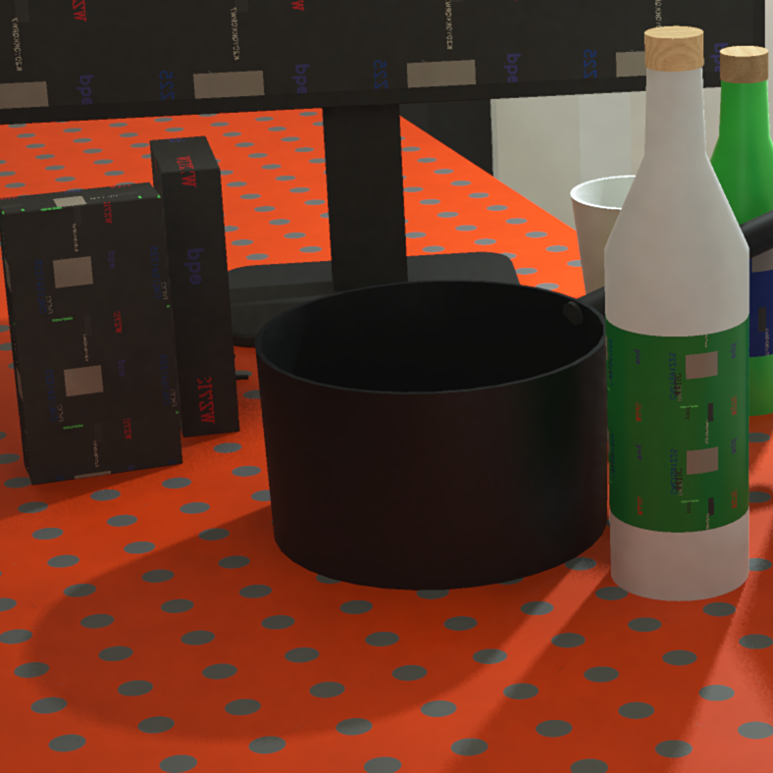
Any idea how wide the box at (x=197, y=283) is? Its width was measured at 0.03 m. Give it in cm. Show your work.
Actual size ≈ 3.0 cm, as given
No estimate is needed, so the answer is 3.0 cm.
